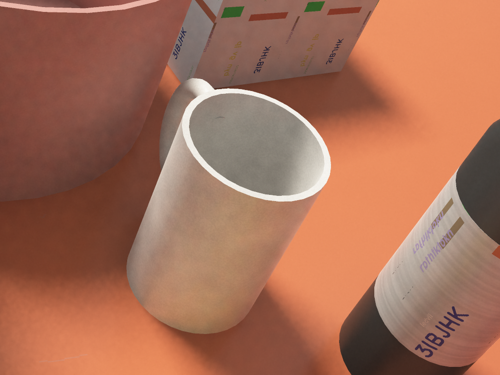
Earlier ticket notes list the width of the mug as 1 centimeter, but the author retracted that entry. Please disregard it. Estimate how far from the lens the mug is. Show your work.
Actual span ≈ 6.5 cm
Edge pixels: (152, 194), (297, 231)
Span in pixels = sqrt((297 - 152)^2 + (231 - 194)^2) = 150 px
Focal length ≈ 800 px
Depth = focal length * actual span / span in pixels = 800 * 6.5 / 150 = 34.7 cm
